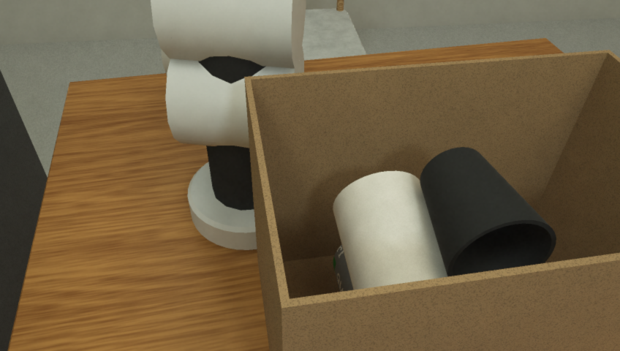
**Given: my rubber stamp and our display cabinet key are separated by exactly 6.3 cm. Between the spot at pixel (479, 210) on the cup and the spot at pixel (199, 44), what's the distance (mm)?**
Around 249 mm.

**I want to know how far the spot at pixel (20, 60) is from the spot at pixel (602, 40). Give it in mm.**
3121 mm or so.

